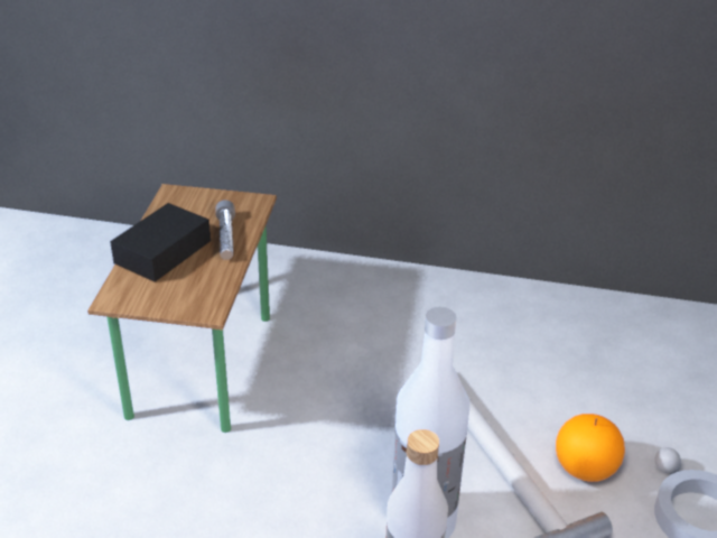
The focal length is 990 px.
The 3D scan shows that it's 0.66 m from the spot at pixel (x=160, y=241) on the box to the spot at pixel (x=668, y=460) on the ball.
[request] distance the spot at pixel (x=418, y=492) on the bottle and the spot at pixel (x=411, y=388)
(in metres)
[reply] It comes to 0.111 m.
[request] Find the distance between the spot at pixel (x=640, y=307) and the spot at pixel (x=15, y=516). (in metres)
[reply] Straight line: 0.902 m.
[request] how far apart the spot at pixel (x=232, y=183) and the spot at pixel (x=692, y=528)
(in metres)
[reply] It comes to 0.82 m.
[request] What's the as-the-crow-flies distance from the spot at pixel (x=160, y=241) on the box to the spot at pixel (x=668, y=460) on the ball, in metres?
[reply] According to the information above, 0.66 m.
